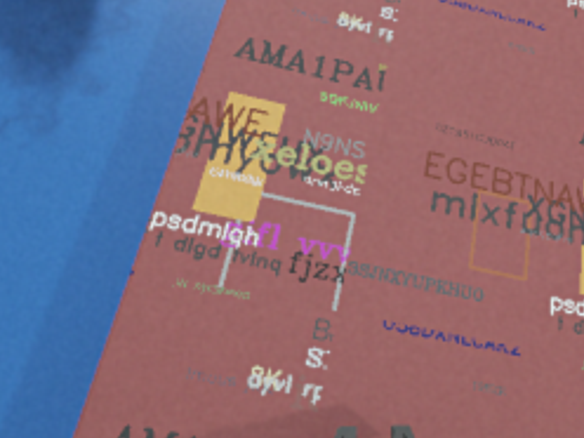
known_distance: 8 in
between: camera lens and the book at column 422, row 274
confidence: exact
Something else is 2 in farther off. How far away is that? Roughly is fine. Going by the figure you gave, it's 10 in.
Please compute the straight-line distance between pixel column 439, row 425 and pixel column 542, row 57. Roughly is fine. Straight line: 6 in.
